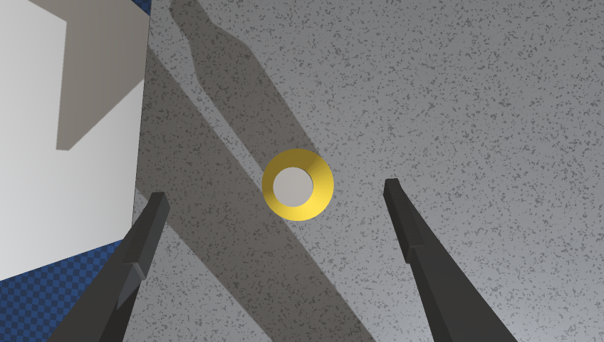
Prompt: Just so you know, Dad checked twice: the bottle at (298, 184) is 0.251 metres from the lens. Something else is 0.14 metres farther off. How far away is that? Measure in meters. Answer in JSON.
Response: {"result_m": 0.391}

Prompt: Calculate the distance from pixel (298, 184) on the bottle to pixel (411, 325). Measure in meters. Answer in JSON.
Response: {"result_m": 0.227}

